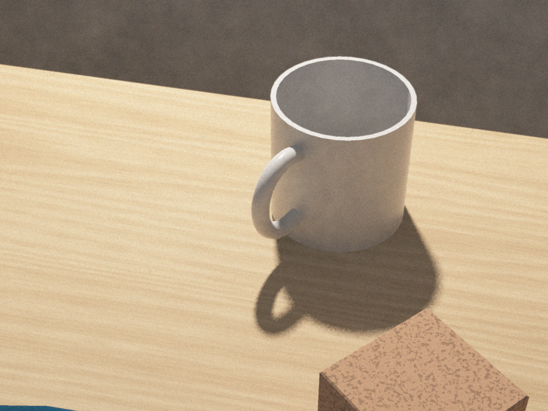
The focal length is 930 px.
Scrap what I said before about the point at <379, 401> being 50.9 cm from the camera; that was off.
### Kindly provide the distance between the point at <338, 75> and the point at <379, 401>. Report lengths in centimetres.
24.3 cm.

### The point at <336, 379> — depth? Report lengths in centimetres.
38.5 cm.

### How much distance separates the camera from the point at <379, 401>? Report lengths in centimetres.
37.7 cm.

